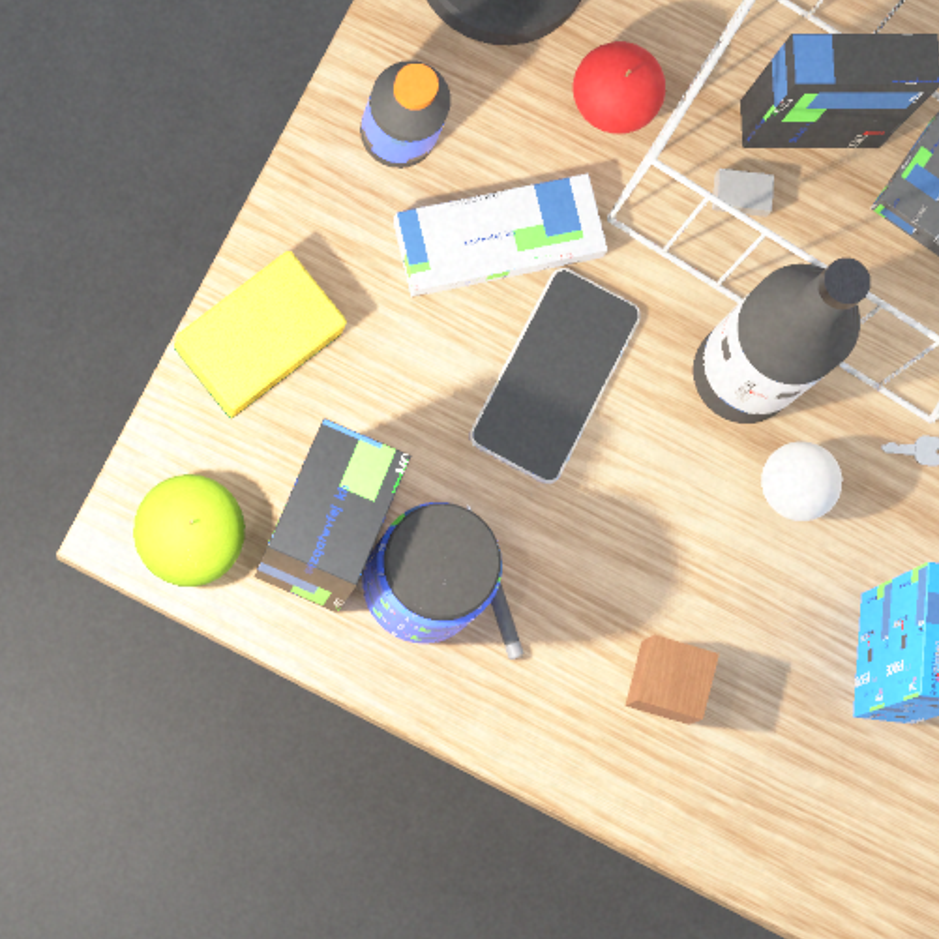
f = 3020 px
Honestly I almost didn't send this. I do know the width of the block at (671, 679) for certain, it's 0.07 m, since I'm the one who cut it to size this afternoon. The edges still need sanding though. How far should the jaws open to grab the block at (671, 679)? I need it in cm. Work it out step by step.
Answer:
Real span ≈ 7.0 cm (from the question)
Answer: 7.0 cm
